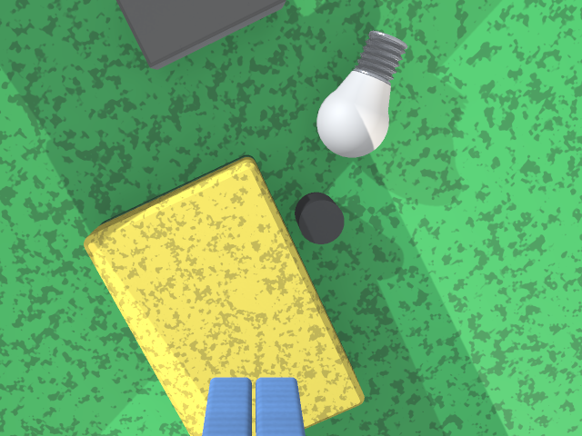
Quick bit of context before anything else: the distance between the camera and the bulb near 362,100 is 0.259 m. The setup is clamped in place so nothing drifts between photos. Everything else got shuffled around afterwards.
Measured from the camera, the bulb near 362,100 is 0.259 m away.
